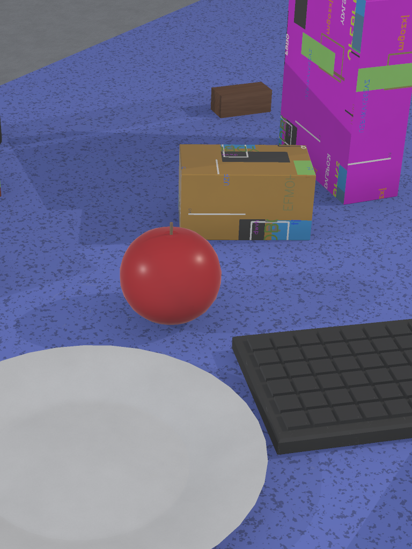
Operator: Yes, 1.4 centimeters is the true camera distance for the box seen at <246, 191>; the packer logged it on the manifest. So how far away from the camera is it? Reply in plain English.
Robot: 1.4 centimeters can't be right. It looks like about 94.2 centimeters.
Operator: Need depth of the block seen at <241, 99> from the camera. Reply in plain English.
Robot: About 122.8 centimeters.
